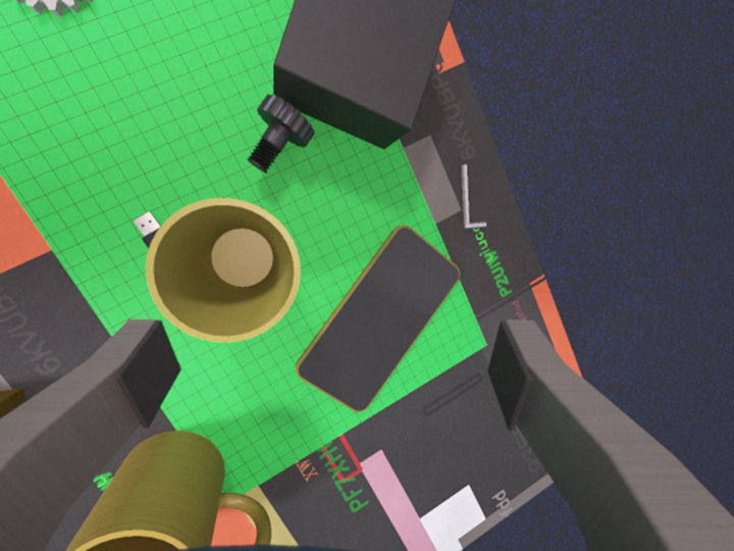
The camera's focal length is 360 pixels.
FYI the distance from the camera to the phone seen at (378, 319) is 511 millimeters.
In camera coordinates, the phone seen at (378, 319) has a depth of 511 millimeters.
